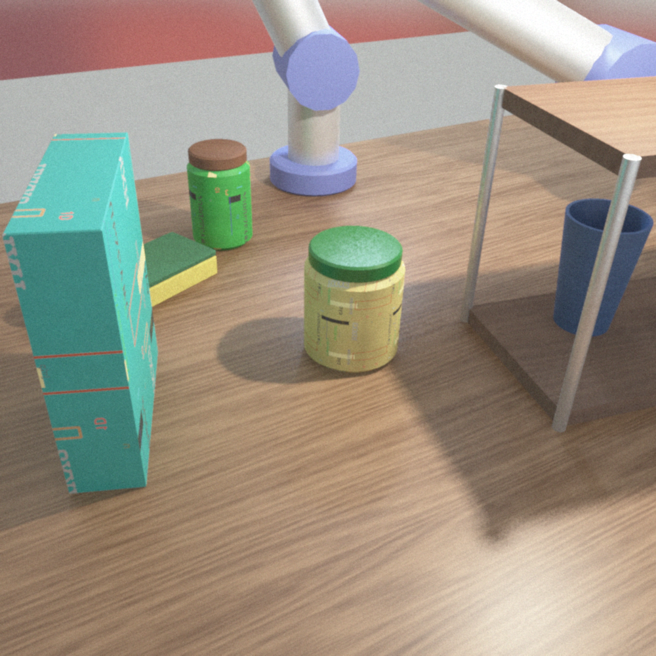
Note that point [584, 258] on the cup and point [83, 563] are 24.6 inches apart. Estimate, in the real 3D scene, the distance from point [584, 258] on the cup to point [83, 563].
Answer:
24.6 inches.
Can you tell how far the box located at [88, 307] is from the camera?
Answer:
Roughly 22.4 inches.
